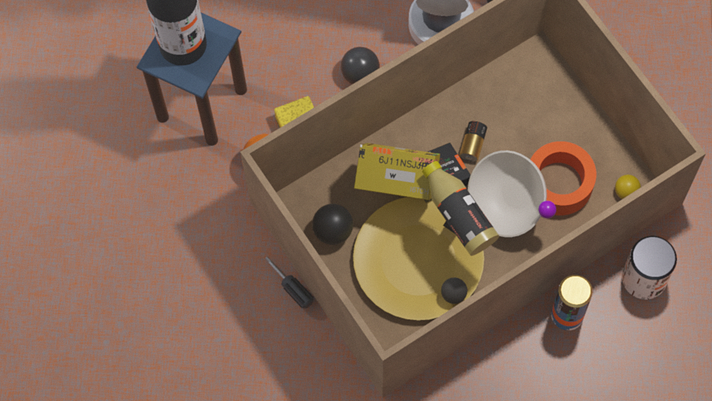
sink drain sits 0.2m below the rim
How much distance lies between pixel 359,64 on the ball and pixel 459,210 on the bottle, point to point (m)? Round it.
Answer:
Straight line: 0.4m.
